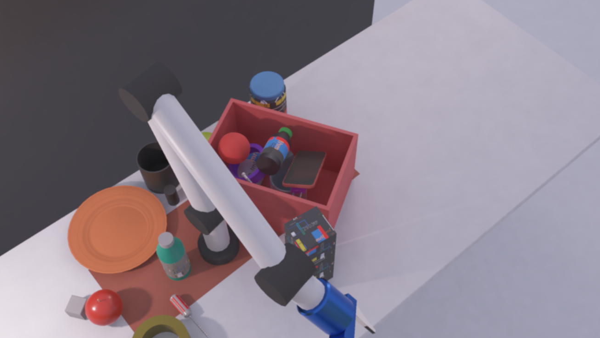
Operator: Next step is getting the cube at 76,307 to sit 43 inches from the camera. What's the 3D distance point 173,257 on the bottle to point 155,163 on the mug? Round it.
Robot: Approx. 13 inches.
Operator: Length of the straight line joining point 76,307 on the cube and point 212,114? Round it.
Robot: Approx. 37 inches.
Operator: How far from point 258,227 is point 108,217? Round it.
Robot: Approx. 23 inches.
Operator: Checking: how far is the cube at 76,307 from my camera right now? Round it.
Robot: Approx. 51 inches.
